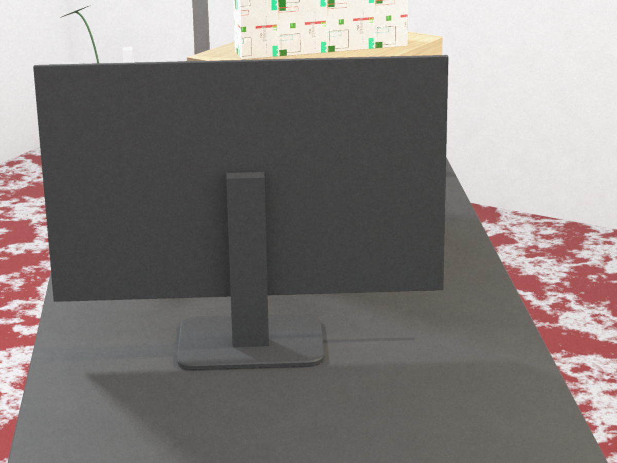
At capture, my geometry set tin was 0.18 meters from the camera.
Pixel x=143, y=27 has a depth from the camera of 5.89 meters.
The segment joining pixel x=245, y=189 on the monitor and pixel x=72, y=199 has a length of 0.25 meters.
